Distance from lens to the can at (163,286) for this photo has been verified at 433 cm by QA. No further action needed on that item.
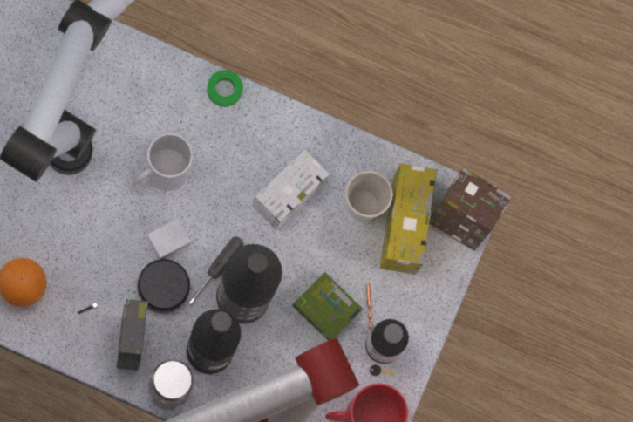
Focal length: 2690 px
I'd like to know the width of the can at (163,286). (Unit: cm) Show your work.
Depth ≈ 433.0 cm (given)
Edges: (137, 286), (189, 286)
Apparent span = 189 - 137 = 52 px
Real span = depth * apparent span / focal length = 433.0 * 52 / 2690 = 8.4 cm
